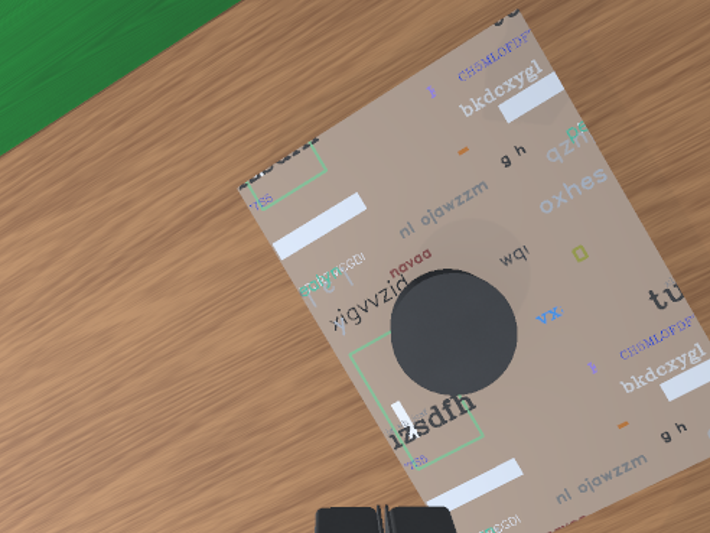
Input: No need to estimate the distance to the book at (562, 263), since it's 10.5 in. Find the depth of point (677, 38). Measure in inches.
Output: 11.7 in
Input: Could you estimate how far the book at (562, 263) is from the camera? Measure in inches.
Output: 10.5 in
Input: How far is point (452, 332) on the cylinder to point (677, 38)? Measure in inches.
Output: 8.3 in
